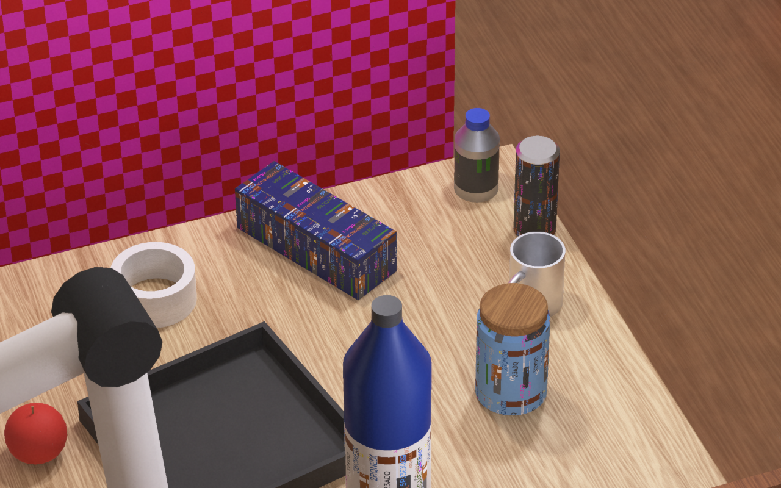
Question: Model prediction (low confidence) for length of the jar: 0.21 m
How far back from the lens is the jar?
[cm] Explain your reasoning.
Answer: Actual size ≈ 15.5 cm
Endpoints: (511, 415), (514, 283)
Apparent size = √((514 − 511)² + (415 − 283)²) = 132 px
Focal length ≈ 2750 px
Distance = focal length × actual size ÷ apparent size = 2750 × 15.5 ÷ 132 = 322.9 cm
